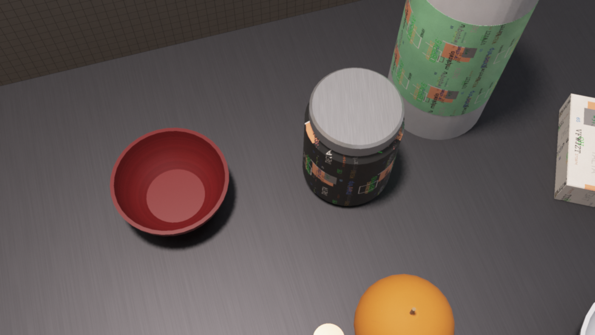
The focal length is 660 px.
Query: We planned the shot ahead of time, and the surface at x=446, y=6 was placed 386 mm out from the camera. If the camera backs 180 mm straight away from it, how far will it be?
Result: 566 mm
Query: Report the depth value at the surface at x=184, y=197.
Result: 485 mm
